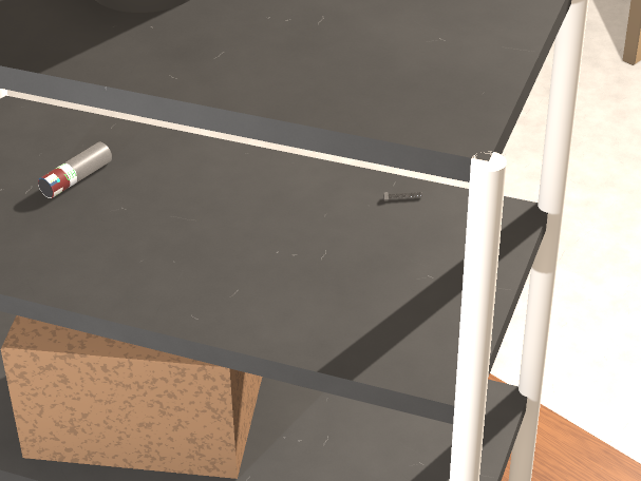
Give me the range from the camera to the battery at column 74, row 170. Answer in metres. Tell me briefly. Depth: 0.877 m.
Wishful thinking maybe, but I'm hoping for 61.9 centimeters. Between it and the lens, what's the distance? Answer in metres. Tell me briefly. About 0.877 m.
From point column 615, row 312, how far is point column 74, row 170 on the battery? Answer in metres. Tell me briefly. 2.133 m or so.
